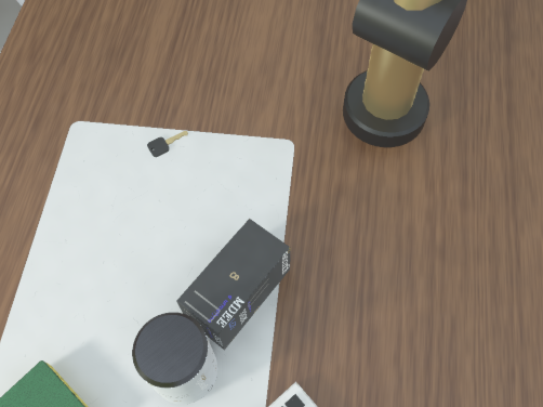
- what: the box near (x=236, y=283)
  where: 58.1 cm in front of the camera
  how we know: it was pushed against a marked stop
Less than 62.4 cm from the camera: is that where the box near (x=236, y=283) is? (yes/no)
yes
